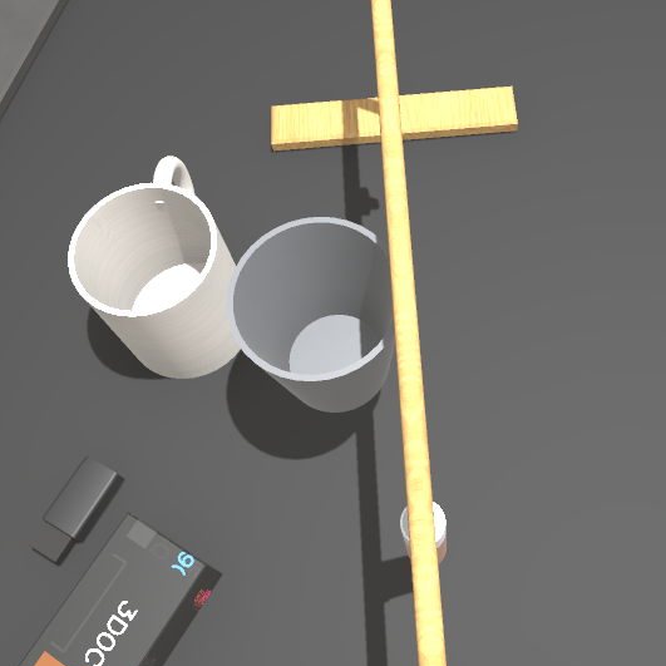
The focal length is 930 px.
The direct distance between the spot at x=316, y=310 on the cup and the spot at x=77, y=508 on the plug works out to 6.5 in.
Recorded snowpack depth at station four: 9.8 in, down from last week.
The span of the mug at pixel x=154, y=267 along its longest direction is 4.6 in.
